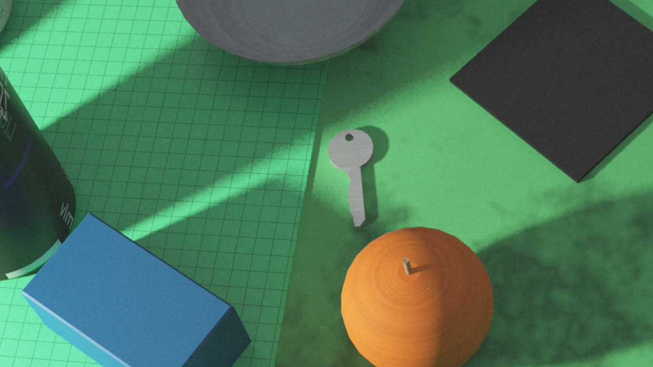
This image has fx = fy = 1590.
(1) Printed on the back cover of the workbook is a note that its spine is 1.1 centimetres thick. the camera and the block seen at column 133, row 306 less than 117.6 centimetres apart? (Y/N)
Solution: Y
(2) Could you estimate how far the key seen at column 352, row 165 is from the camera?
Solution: 70 centimetres
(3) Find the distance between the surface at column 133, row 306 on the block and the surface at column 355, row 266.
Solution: 9.3 centimetres
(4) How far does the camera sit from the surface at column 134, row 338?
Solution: 63.6 centimetres
